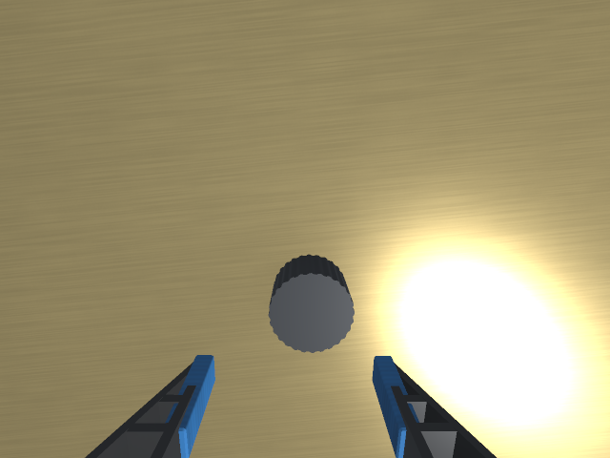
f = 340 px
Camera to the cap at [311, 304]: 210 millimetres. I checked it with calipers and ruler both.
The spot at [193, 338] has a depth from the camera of 258 millimetres.
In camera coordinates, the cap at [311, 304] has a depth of 210 millimetres.
